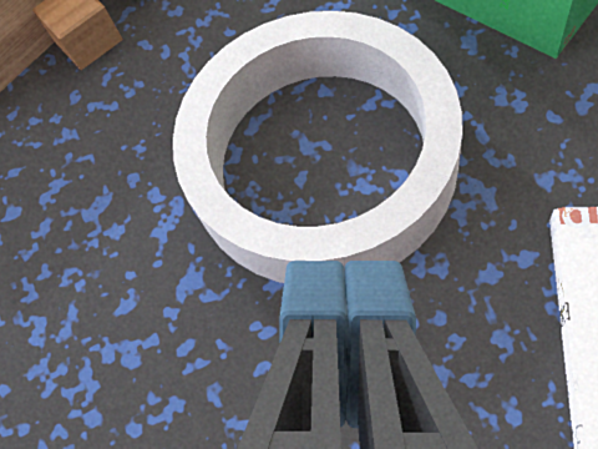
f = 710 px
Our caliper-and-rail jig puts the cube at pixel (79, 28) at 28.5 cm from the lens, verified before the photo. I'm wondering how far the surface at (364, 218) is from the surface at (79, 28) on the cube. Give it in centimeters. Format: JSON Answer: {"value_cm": 14.4}
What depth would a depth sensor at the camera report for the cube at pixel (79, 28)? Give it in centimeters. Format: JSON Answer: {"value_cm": 28.5}
